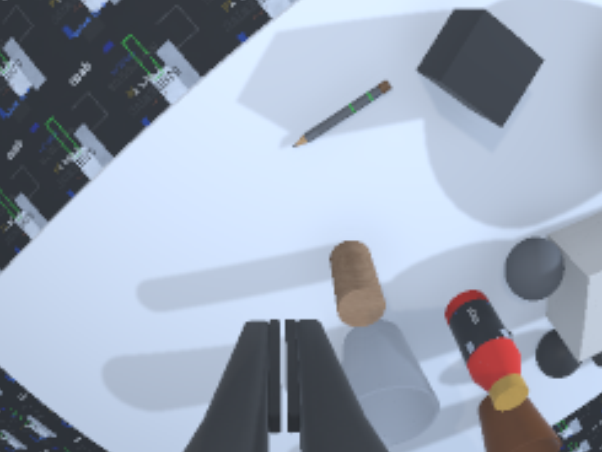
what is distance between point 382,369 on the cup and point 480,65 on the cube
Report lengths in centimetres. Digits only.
23.8

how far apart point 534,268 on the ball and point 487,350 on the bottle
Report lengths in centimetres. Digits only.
7.7

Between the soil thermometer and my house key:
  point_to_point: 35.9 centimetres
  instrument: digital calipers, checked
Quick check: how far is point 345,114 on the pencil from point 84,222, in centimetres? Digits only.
24.3

